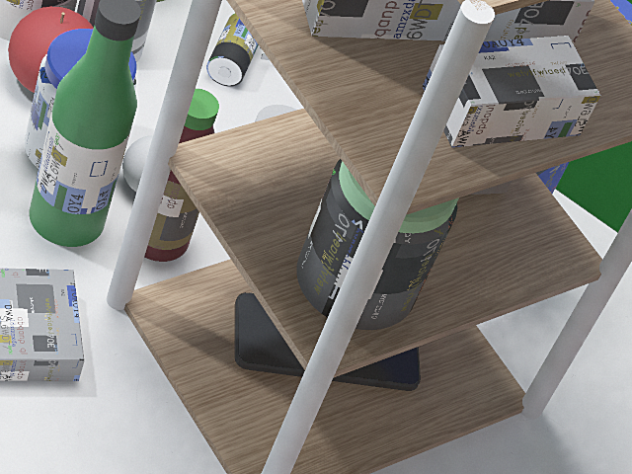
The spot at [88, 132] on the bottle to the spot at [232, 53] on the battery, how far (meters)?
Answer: 0.26
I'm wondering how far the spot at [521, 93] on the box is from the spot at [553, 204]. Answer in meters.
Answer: 0.26
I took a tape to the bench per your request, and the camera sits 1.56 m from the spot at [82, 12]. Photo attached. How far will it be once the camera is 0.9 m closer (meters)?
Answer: 0.66
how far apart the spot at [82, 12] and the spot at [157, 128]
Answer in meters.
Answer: 0.28
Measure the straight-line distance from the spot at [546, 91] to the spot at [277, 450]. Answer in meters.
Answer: 0.3
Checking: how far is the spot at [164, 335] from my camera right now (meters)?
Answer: 1.43
